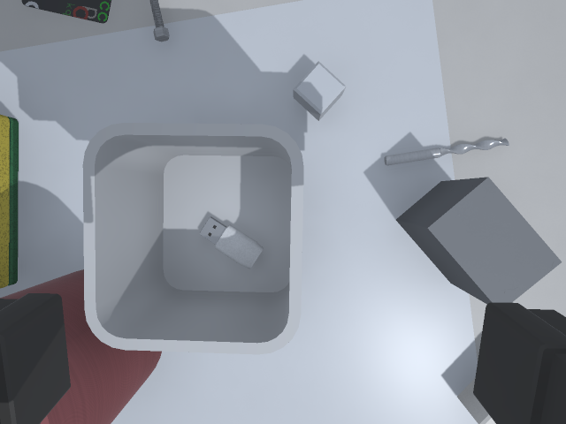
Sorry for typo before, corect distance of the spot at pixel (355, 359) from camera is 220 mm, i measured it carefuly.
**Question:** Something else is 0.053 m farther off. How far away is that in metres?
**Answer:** 0.273 m

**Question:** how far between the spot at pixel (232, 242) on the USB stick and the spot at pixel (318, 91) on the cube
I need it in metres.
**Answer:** 0.097 m

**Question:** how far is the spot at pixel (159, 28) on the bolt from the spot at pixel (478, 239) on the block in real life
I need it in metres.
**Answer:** 0.203 m

